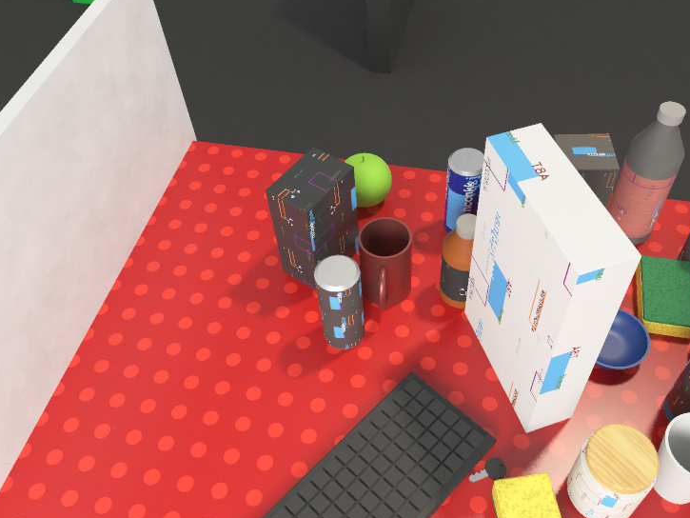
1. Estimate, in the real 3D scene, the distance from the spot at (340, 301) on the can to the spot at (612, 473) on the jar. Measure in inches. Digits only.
13.3
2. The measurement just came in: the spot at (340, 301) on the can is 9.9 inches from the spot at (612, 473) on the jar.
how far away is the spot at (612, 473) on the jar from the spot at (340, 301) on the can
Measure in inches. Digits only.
9.9
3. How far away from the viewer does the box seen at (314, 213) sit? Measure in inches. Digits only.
24.1
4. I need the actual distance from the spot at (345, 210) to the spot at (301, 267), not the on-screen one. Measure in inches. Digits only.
2.9
